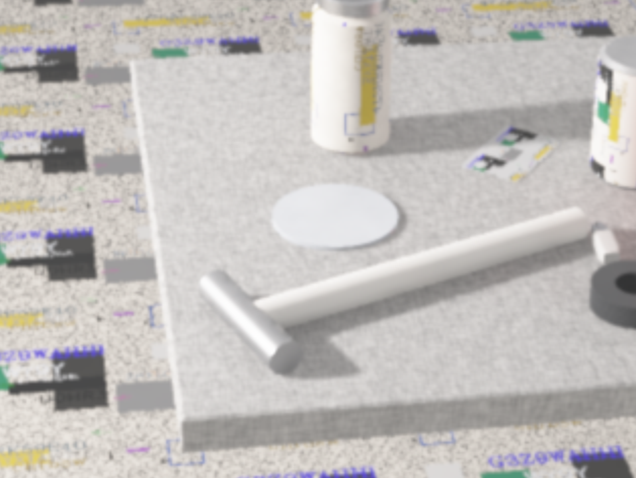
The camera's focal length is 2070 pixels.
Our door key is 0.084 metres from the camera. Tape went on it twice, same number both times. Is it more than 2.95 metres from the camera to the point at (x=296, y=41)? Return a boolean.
true
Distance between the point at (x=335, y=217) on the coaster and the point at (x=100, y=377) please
approximately 1.27 metres
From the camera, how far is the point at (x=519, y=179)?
approximately 1.71 metres
